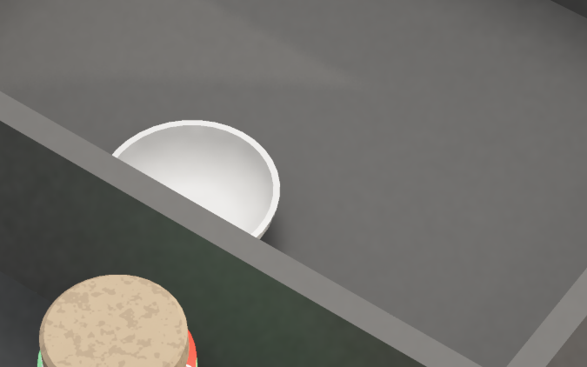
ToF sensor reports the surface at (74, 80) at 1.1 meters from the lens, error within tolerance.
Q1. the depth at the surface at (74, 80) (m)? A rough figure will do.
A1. 1.1 meters

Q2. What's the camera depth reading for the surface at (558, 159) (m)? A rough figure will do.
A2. approx. 1.07 meters

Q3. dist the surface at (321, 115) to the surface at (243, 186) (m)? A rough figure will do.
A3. approx. 0.06 meters

